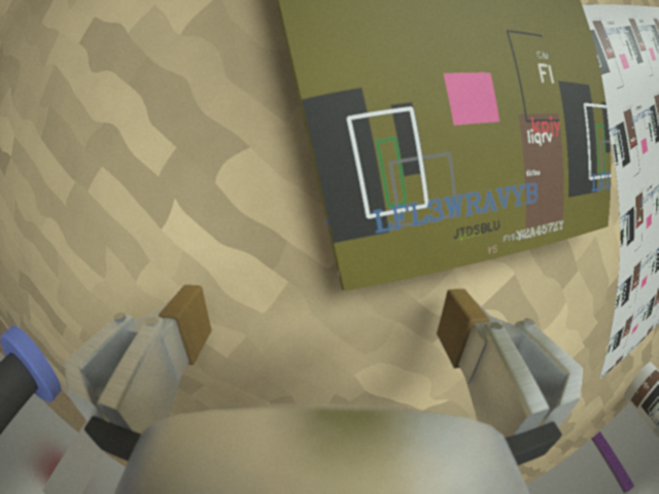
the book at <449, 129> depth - 8.4 cm
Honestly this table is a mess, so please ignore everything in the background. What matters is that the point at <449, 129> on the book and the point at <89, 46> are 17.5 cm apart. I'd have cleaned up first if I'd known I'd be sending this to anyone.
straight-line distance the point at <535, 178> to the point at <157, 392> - 15.2 cm
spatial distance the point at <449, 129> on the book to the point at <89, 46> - 17.5 cm
